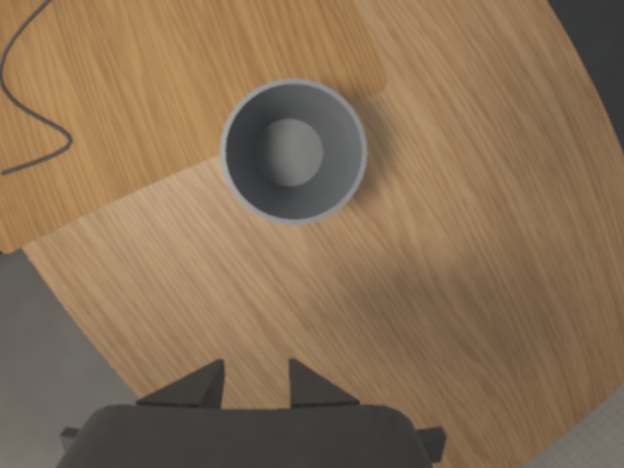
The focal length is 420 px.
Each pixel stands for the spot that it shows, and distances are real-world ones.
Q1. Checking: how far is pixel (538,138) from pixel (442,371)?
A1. Roughly 9.4 in.

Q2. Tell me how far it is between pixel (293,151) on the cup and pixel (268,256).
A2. Roughly 3.5 in.

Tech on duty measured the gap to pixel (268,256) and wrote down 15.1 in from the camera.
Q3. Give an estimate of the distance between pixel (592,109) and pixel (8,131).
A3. Roughly 24.2 in.

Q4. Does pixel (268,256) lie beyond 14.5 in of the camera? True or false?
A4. True.

